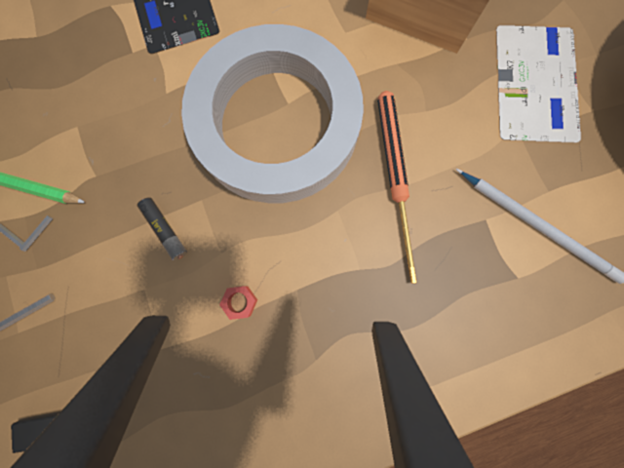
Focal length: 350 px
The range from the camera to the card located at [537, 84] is 24.2 cm.
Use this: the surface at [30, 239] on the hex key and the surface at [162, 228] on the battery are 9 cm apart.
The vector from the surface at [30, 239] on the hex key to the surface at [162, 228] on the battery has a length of 9 cm.
